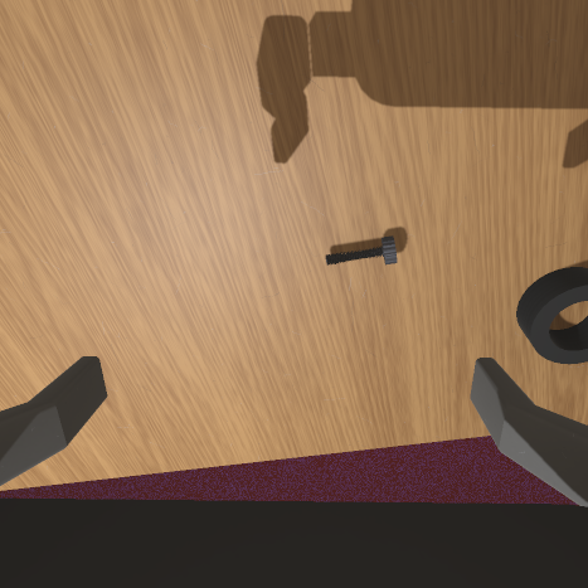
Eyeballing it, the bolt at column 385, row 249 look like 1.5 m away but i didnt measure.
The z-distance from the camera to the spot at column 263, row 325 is 0.243 m.
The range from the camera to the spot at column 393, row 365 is 0.25 m.
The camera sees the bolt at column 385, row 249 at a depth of 0.195 m.
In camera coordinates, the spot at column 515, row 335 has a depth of 0.23 m.
